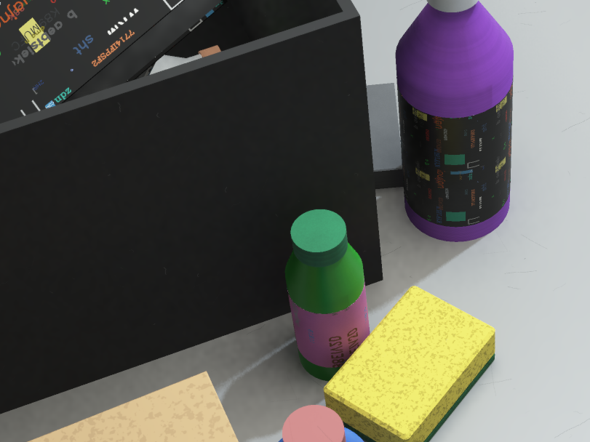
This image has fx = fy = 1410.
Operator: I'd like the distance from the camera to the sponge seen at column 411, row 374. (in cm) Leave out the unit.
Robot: 79.7
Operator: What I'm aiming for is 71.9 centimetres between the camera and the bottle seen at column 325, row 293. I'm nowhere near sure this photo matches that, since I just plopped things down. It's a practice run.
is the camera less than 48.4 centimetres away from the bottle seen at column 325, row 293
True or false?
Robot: false
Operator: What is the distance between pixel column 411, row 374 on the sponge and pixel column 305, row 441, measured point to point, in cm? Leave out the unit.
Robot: 13.7
